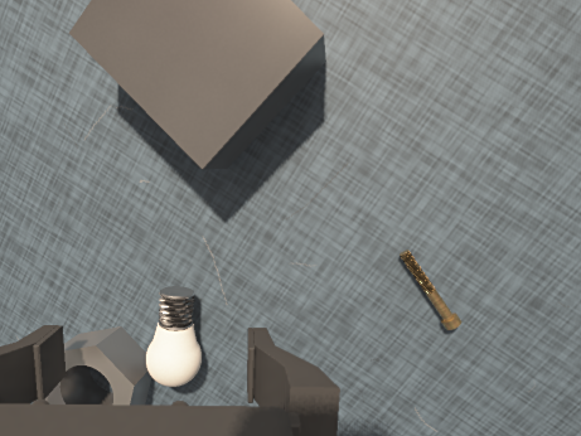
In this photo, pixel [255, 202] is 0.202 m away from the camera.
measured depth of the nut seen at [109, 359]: 0.193 m
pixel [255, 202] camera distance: 0.202 m
